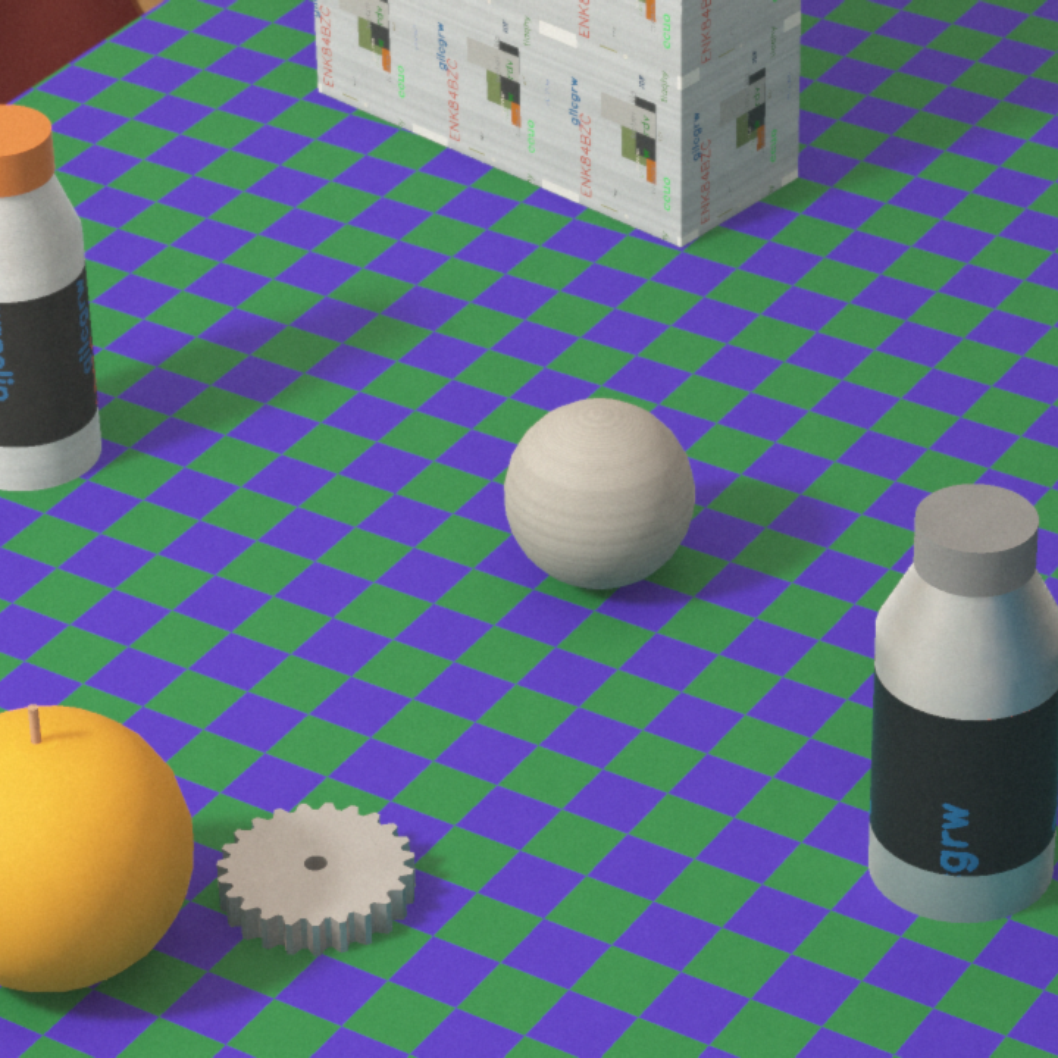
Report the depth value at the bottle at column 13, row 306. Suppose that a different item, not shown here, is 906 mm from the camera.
Somewhere near 1215 mm.
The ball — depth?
Around 1175 mm.
